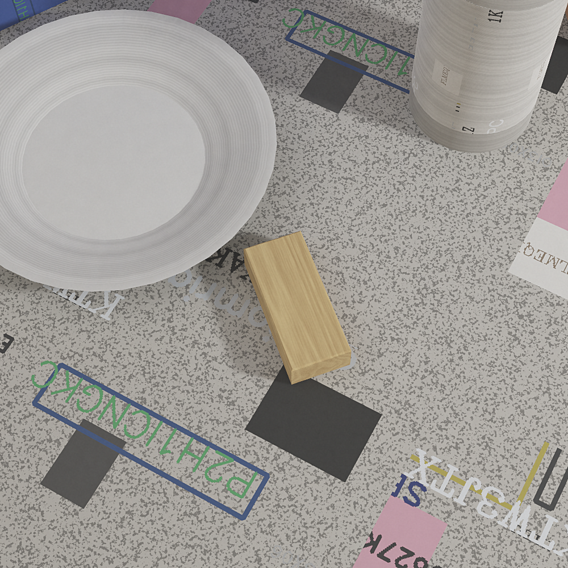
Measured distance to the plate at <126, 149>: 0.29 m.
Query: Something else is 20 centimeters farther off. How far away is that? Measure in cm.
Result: That comes to 49 centimeters.
